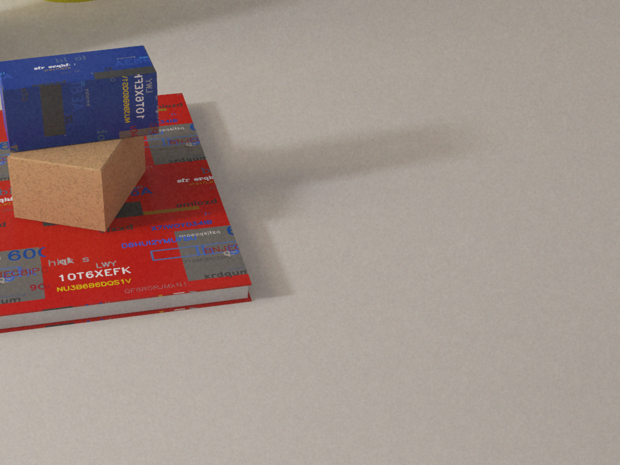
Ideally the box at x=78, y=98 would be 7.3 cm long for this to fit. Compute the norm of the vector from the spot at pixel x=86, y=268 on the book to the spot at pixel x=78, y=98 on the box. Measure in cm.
roughly 8.9 cm
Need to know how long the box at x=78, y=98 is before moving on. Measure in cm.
roughly 8.1 cm
